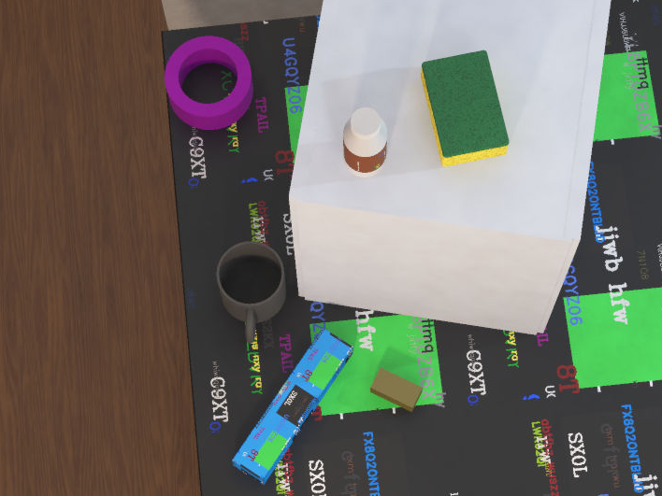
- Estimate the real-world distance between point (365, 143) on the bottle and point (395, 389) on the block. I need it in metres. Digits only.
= 0.48
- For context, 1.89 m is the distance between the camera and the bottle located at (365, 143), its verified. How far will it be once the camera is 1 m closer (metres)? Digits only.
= 0.89
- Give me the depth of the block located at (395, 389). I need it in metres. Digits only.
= 2.28
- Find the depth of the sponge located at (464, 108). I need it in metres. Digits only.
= 1.96
